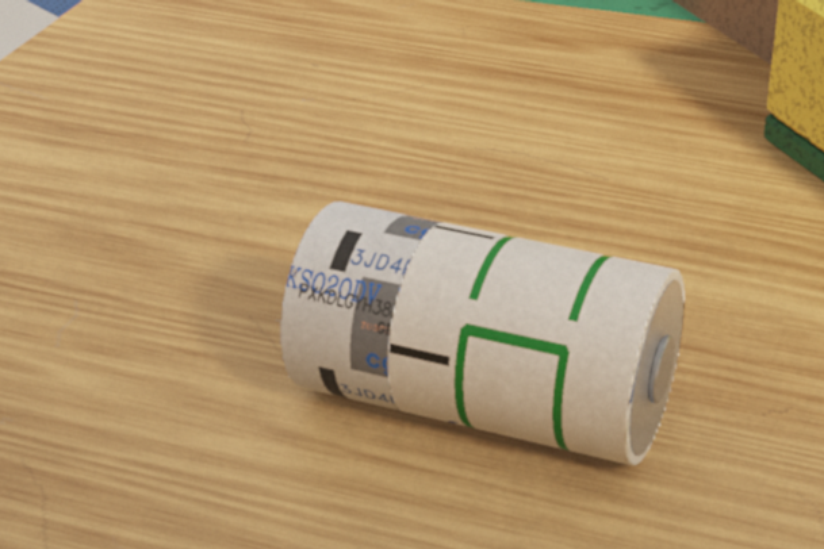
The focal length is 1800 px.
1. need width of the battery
My estimate is 3.2 cm.
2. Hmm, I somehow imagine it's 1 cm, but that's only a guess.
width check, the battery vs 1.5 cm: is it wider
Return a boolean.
true
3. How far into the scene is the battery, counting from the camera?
Approximately 28.7 cm.
